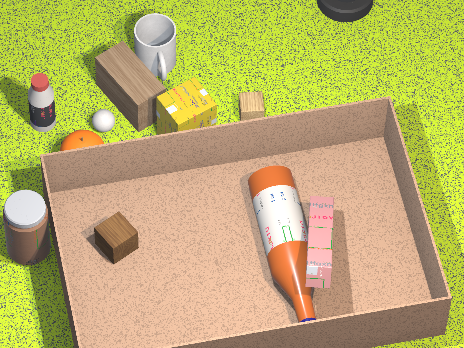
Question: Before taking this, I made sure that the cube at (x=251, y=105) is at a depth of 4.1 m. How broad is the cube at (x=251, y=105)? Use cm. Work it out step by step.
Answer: Distance ≈ 410.0 cm (your figure)
Edges: (239, 106), (263, 104)
Size in pixels = √((263 − 239)² + (106 − 104)²) = 24 px
Focal length ≈ 2380 px
True size = distance × size in pixels / focal length = 410.0 × 24 / 2380 = 4.1 cm
